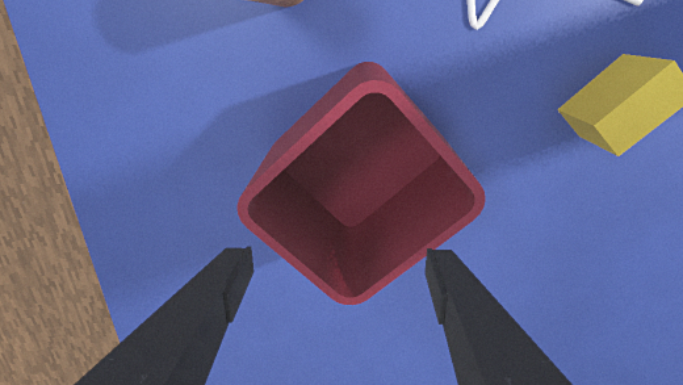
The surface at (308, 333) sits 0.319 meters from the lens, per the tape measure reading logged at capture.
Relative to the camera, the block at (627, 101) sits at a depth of 0.196 meters.
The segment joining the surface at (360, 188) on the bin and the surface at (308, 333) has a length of 0.136 meters.
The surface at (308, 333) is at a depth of 0.319 meters.
